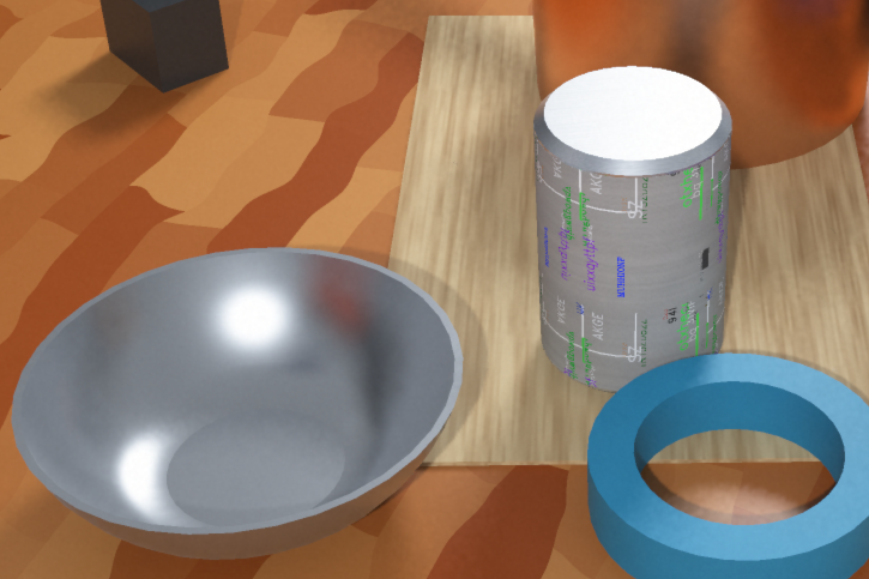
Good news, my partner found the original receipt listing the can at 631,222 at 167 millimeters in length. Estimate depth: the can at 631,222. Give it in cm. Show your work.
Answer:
Physical span ≈ 16.7 cm (from the question)
Edge pixels: (632, 67), (632, 379)
Span in pixels = 379 - 67 = 312 px
Focal length ≈ 1800 px
Distance from the camera = focal length · physical span / span in pixels = 1800 · 16.7 / 312 = 96.3 cm
